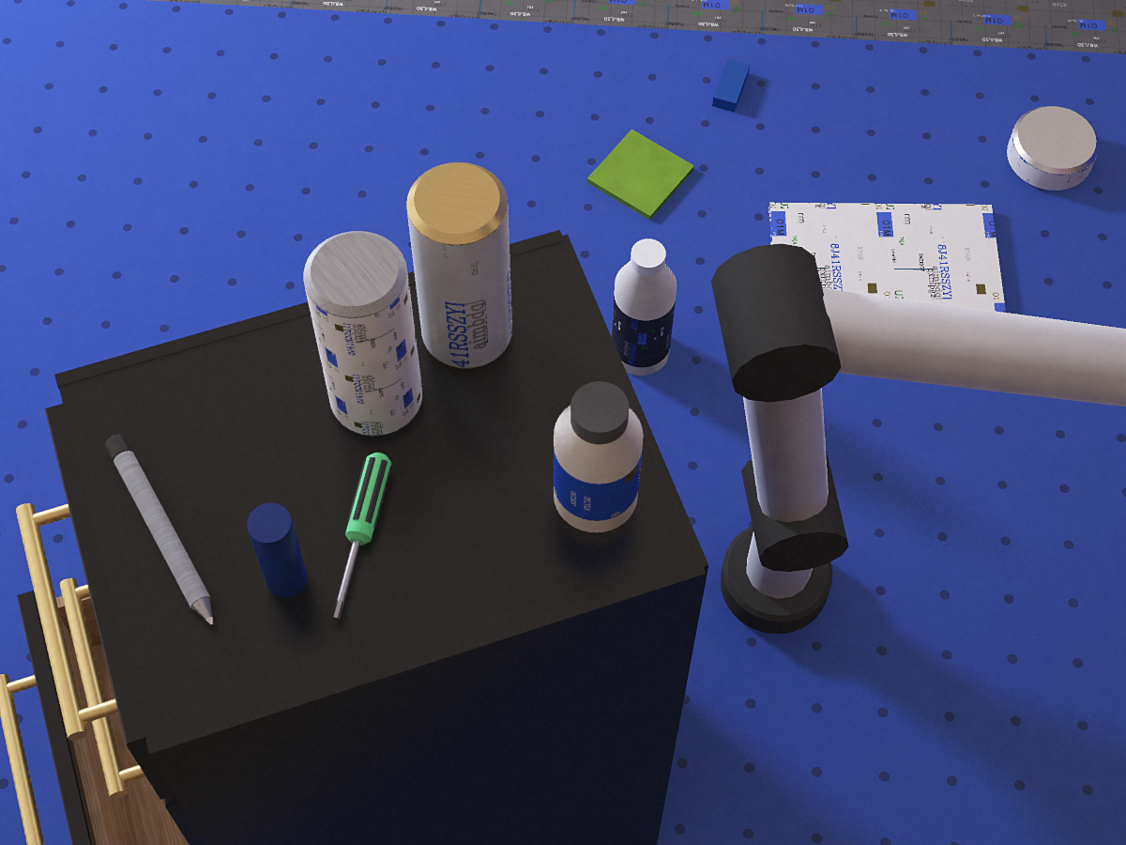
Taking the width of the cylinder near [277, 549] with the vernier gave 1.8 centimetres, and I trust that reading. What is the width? 1.8 centimetres.
